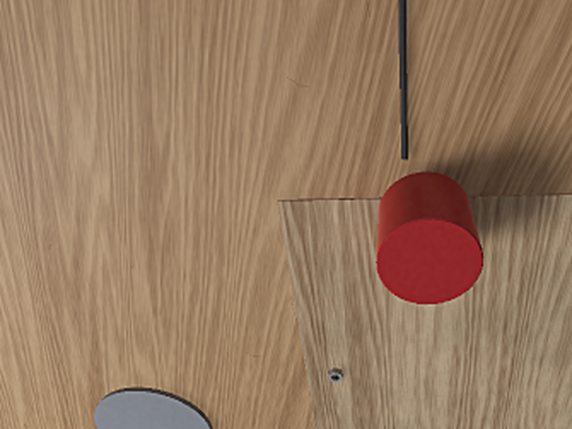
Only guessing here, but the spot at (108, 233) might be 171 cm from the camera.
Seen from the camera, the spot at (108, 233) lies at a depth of 32 cm.
